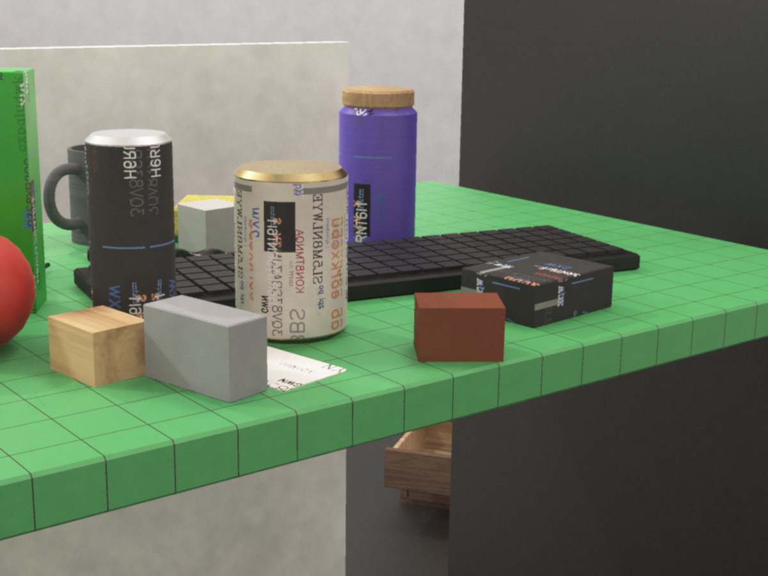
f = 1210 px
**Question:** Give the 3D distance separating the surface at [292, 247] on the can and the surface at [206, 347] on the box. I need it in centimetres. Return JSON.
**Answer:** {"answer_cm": 11.5}

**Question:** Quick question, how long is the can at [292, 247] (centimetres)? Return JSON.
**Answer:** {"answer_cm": 12.1}

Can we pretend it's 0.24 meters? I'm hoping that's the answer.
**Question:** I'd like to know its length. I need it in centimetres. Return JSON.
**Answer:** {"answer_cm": 12.1}

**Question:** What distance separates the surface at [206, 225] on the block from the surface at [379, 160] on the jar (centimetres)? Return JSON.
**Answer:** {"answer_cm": 15.6}

